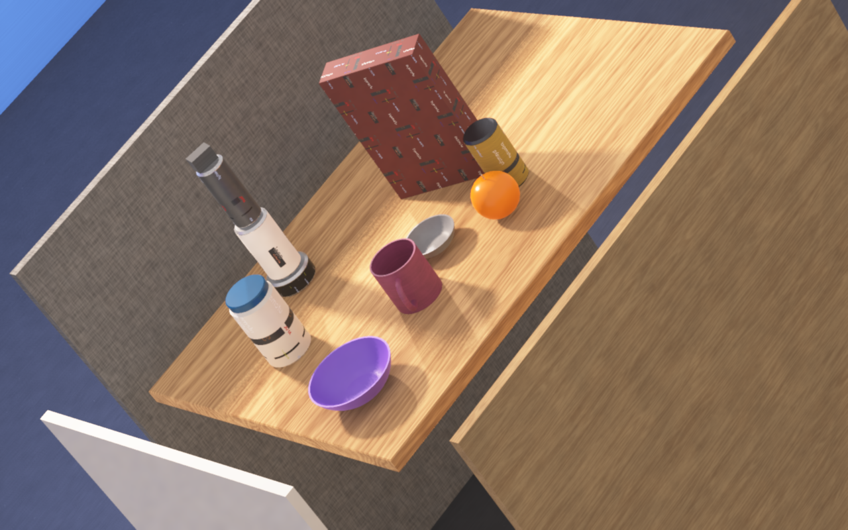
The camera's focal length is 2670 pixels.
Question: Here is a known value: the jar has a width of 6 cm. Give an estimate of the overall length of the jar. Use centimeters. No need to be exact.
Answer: 12 cm

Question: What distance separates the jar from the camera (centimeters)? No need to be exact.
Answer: 321 cm

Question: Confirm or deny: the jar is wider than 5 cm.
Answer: yes

